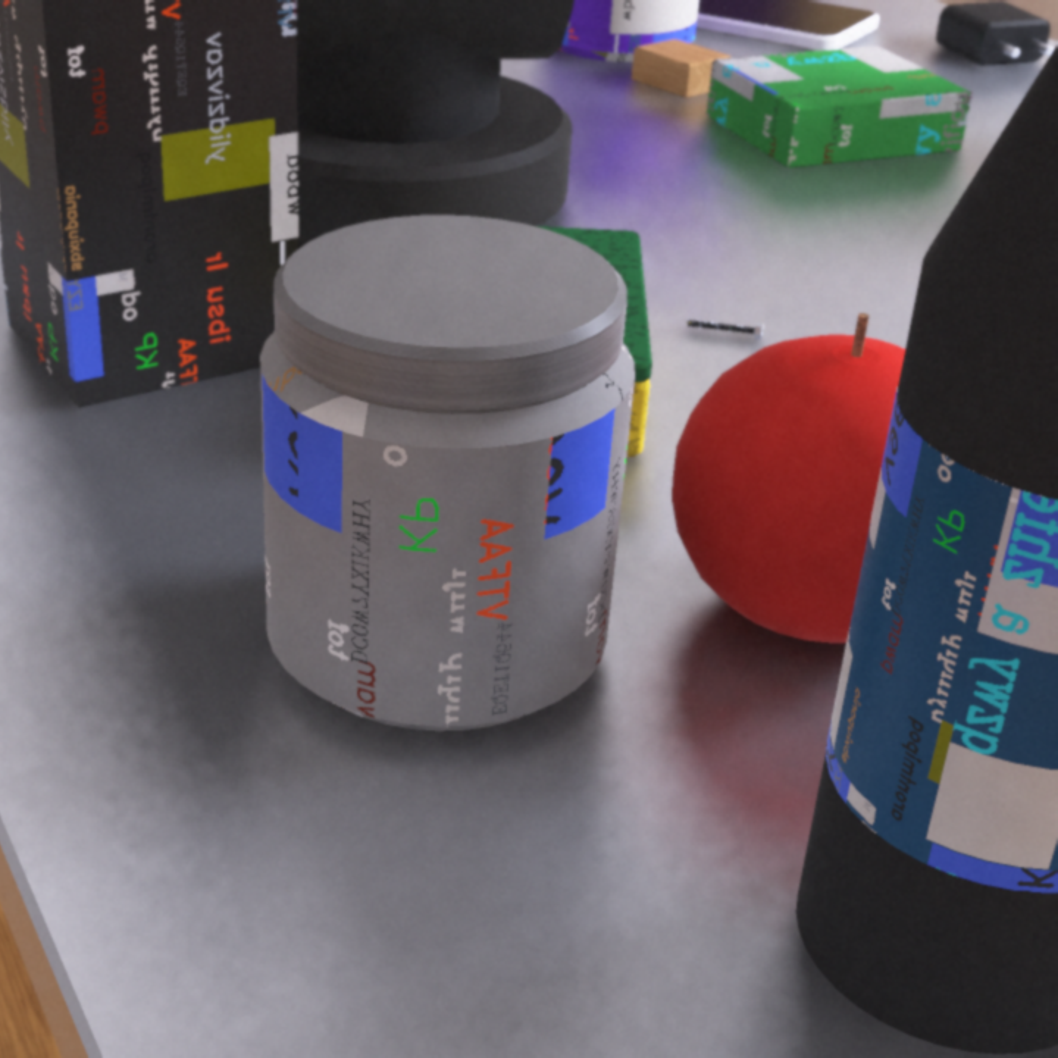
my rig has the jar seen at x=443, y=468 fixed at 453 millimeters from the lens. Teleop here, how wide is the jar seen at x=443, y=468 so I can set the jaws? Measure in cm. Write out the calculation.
Distance from the camera = 45.3 cm, as given
Opposite edges: (263, 472), (623, 472)
Size in the image = 623 - 263 = 360 px
Focal length: about 1670 px
True size = distance from the camera * size in the image / focal length = 45.3 * 360 / 1670 = 9.8 cm
